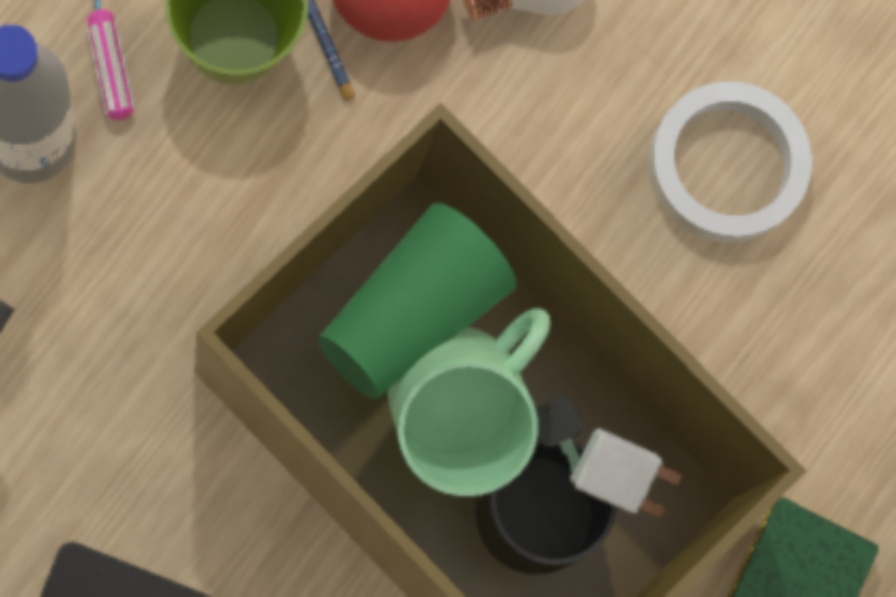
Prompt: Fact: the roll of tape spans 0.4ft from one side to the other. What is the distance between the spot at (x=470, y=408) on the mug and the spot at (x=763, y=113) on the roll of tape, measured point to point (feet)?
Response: About 1.1ft.

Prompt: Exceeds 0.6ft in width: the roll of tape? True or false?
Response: False.

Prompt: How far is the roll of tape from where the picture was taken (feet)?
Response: About 6.9ft.

